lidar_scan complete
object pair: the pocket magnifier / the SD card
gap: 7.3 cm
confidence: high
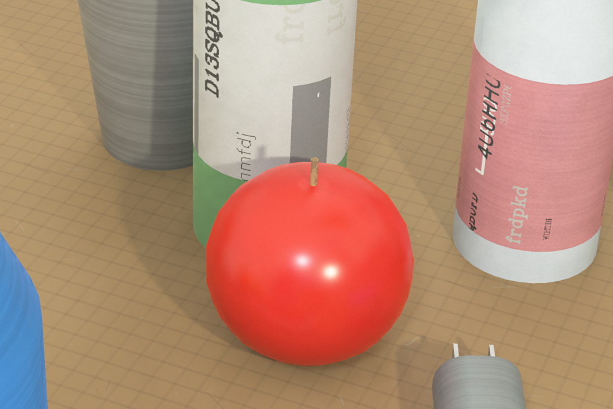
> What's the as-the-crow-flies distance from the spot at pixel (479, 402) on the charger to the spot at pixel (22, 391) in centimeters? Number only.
26.3
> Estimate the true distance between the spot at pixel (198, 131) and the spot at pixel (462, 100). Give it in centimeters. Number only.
16.8
